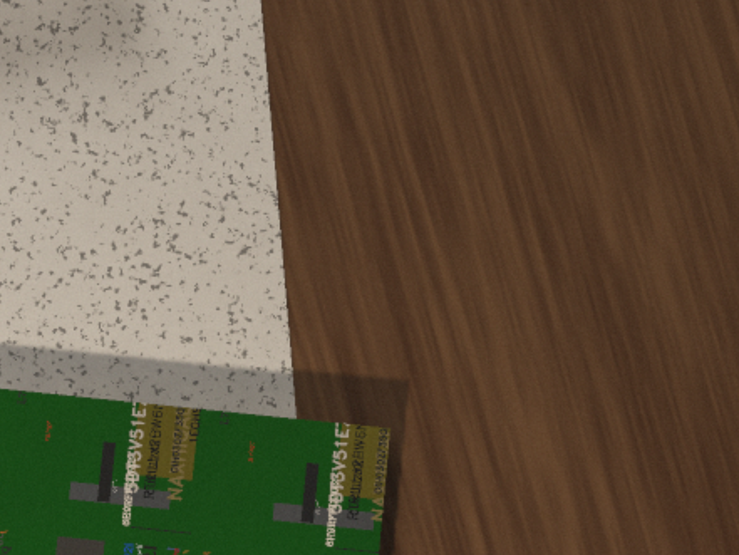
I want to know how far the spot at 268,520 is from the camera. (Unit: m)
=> 1.73 meters or so.
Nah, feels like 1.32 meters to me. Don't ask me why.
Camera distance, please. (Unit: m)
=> I'd say 1.73 meters.
